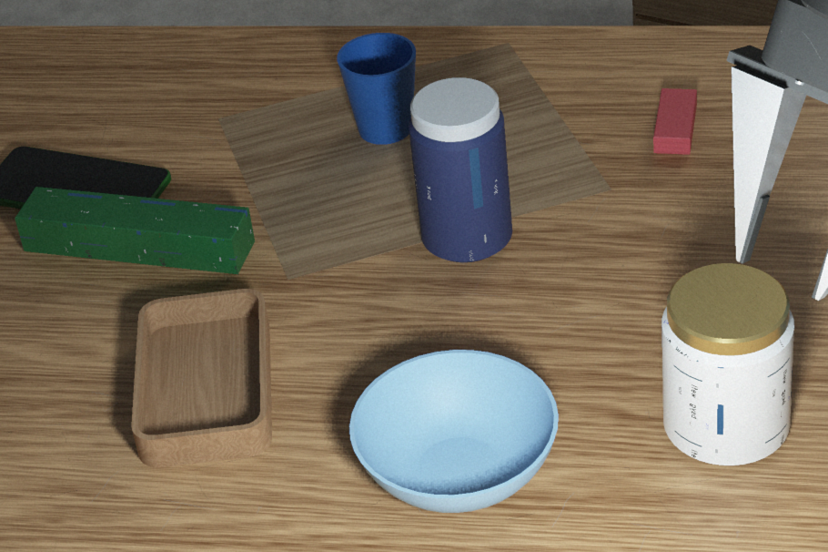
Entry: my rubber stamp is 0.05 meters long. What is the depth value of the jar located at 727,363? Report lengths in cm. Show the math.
True size ≈ 13.7 cm
Endpoints: (727, 263), (727, 465)
Size in the image = 465 - 263 = 202 px
Focal length ≈ 1880 px
Depth = focal length * true size / size in the image = 1880 * 13.7 / 202 = 127.5 cm
